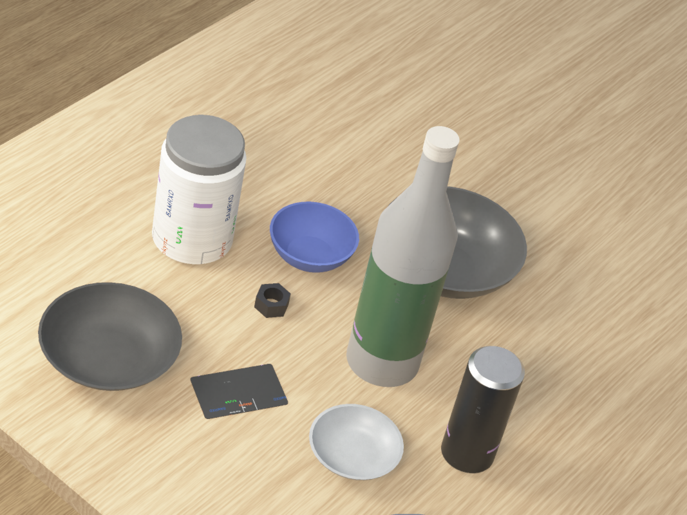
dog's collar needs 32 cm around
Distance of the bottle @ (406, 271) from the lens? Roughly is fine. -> 158 cm
